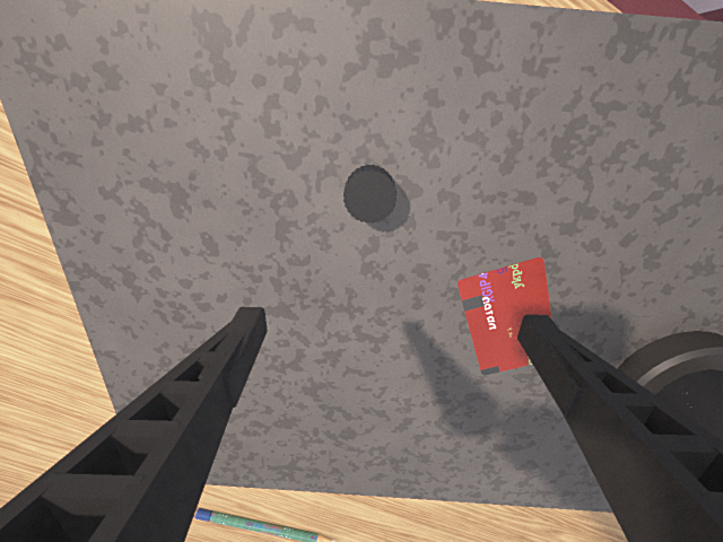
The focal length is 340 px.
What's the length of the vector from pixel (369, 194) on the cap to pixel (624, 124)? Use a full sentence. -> Pixel (369, 194) on the cap and pixel (624, 124) are 13.6 cm apart.
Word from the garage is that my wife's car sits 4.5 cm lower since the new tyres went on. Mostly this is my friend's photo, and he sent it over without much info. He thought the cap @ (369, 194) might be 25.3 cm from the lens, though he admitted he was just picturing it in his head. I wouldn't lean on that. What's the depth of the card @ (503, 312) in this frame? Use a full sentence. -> The camera sees the card @ (503, 312) at a depth of 23 cm.
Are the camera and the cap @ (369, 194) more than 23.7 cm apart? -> nope
